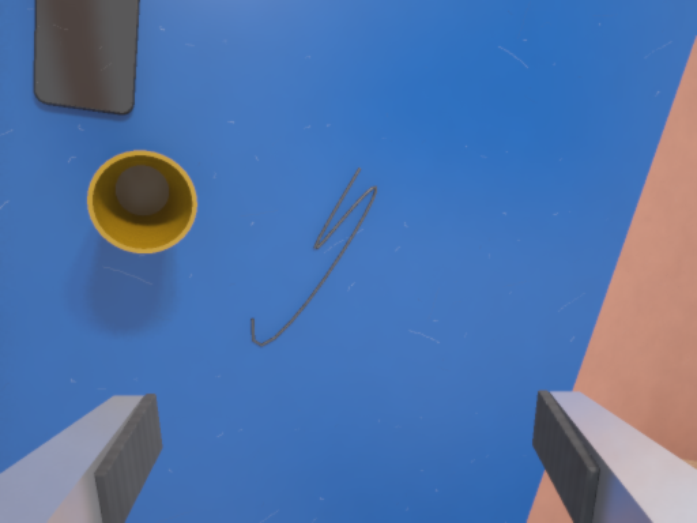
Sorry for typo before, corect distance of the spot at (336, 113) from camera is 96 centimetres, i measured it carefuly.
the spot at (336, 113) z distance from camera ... 96 centimetres
